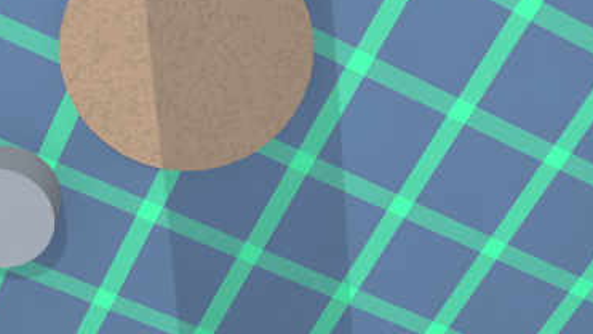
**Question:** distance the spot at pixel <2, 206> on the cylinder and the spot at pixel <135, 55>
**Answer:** ~81 mm

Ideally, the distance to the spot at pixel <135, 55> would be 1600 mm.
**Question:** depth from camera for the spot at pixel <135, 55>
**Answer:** ~353 mm

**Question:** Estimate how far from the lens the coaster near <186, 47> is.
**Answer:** ~354 mm

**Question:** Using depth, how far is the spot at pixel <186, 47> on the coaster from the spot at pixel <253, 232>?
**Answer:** ~91 mm

